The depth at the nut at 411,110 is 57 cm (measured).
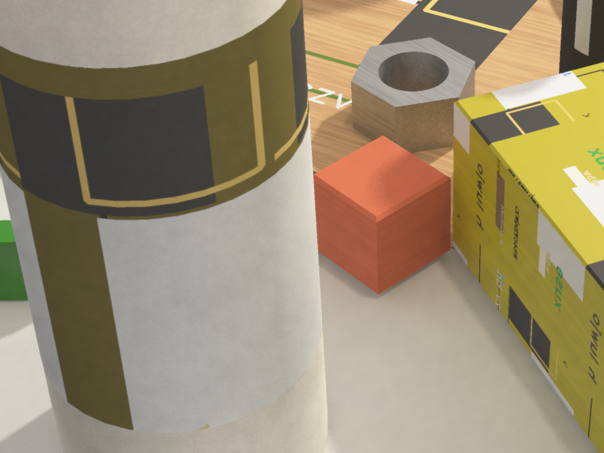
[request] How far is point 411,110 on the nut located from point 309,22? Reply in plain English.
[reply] I get 10 cm.
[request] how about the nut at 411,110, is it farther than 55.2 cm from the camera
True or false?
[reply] true
